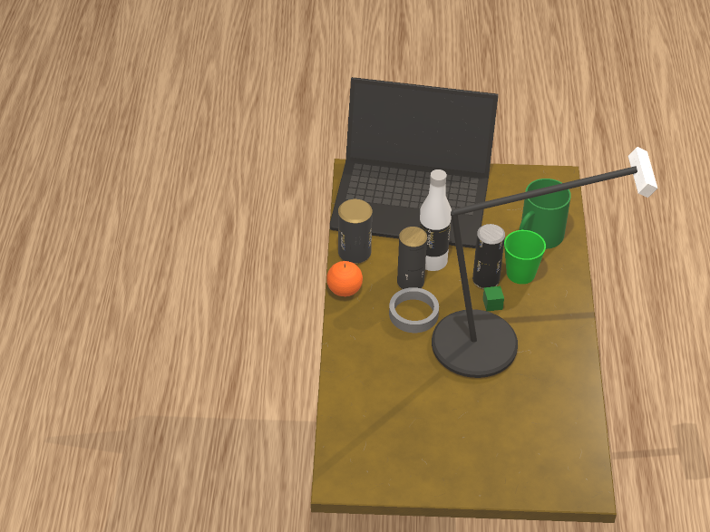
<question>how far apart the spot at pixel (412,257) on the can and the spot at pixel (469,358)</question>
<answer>0.22 m</answer>
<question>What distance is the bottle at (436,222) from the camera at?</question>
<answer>2.68 m</answer>
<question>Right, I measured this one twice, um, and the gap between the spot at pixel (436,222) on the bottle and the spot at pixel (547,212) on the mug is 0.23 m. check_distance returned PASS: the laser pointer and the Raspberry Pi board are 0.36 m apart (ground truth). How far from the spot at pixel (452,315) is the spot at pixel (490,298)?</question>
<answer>0.08 m</answer>
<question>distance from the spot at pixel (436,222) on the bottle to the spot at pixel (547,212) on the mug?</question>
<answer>0.23 m</answer>
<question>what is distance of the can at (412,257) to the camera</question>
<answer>2.65 m</answer>
